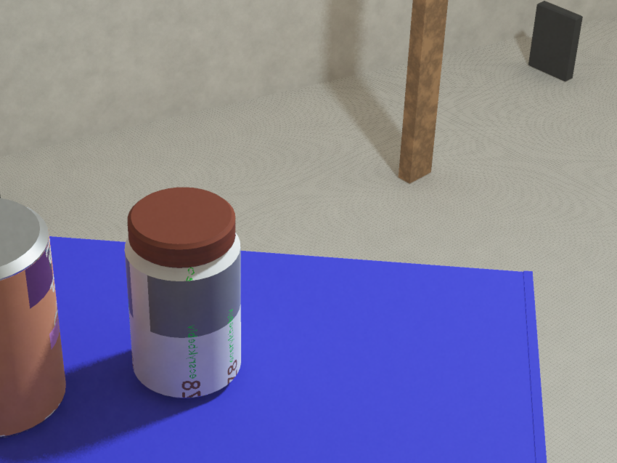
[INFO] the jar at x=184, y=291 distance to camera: 66.9 centimetres
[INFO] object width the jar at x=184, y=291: 5.9 centimetres
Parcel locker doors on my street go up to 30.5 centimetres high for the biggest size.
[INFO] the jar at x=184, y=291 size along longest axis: 11.4 centimetres
